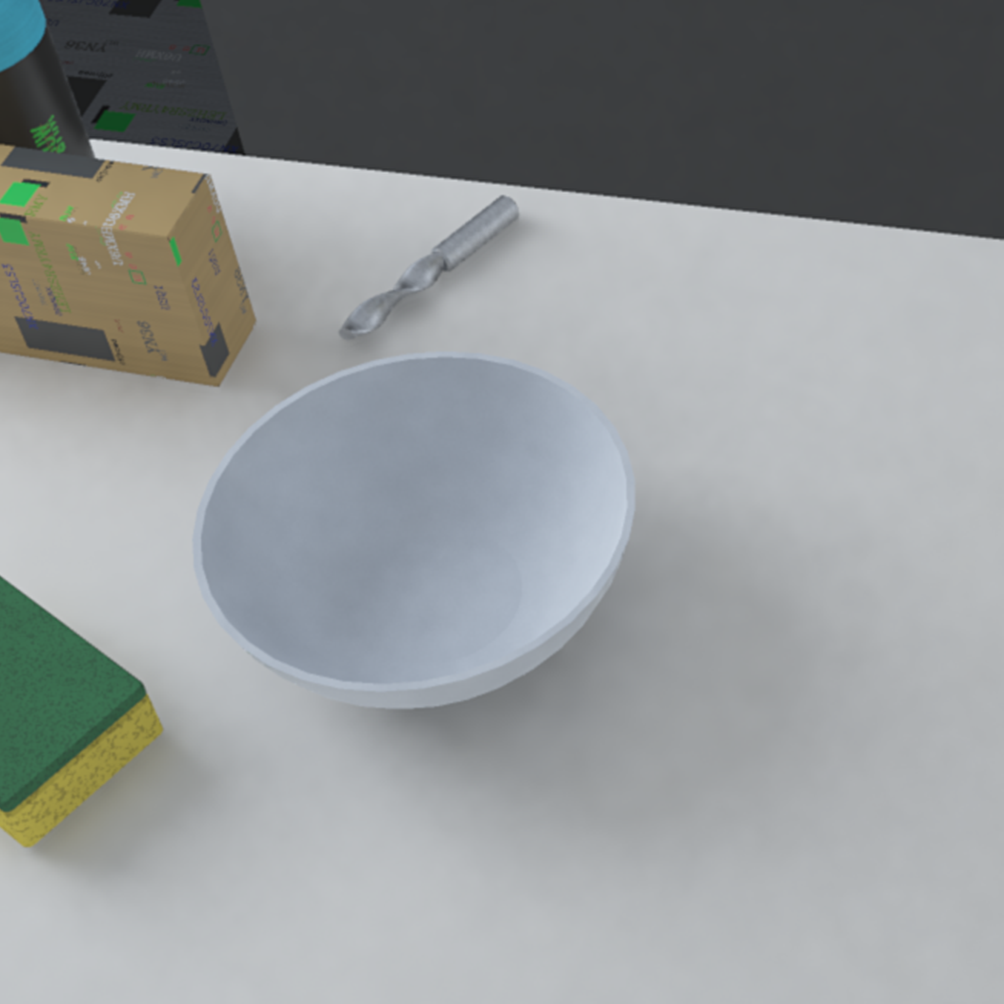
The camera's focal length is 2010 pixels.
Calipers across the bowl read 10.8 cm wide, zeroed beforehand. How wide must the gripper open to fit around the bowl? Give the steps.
Real span ≈ 10.8 cm (from the question)
So the width is 10.8 cm.
